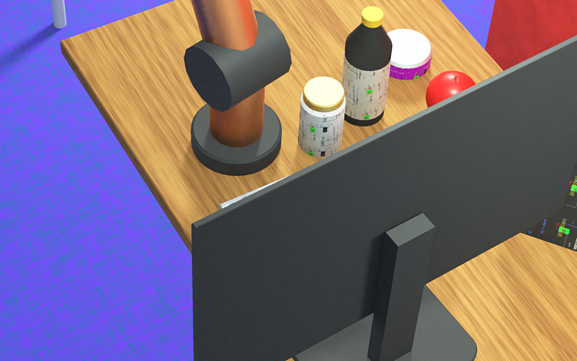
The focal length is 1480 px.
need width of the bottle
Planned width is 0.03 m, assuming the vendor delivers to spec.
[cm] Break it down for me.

Depth ≈ 215.0 cm
Opposite edges: (343, 64), (389, 68)
Size in pixels = sqrt((389 - 343)^2 + (68 - 64)^2) = 46 px
True size = depth * size in pixels / focal length = 215.0 * 46 / 1480 = 6.7 cm
